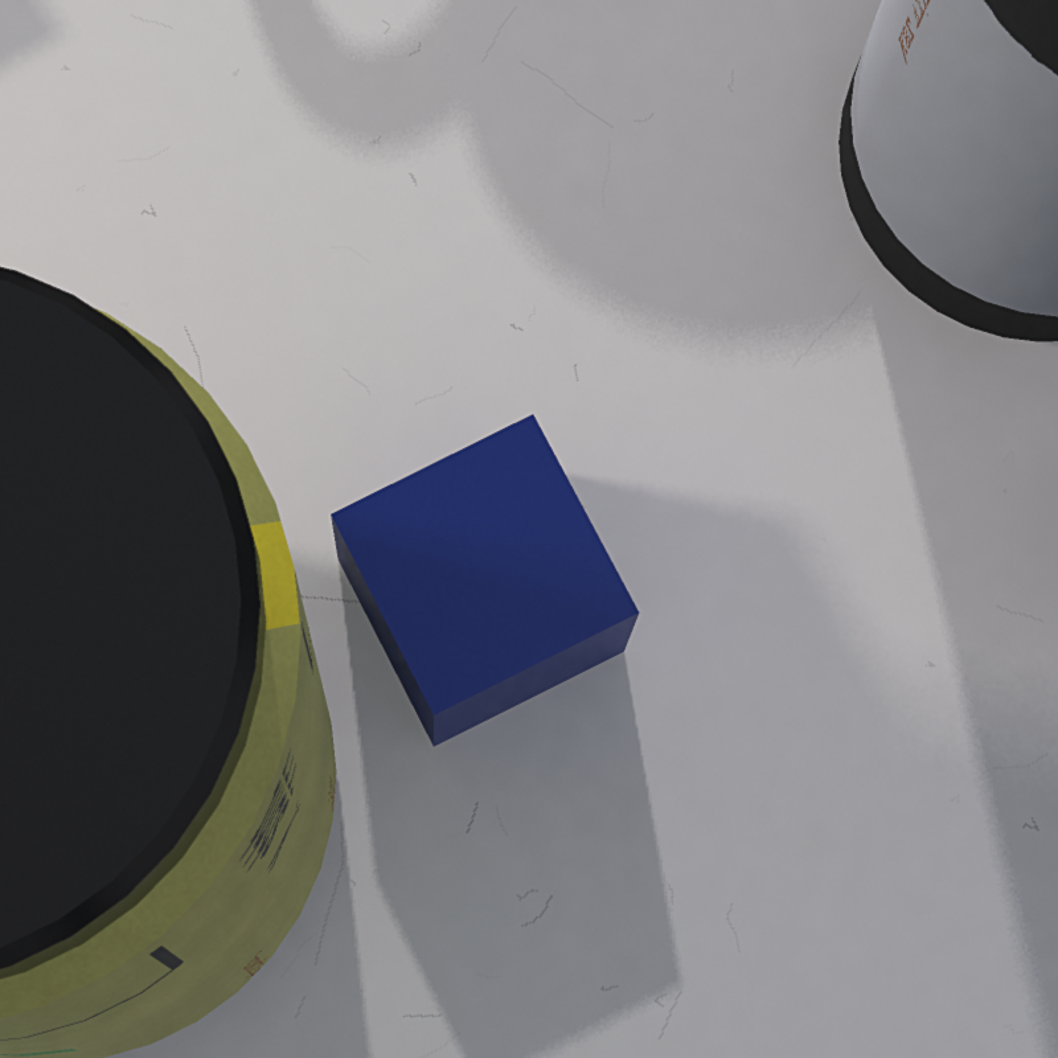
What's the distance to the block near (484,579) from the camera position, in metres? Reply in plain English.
Depth: 0.428 m.
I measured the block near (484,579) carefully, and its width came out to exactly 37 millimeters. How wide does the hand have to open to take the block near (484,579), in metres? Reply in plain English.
0.037 m wide.
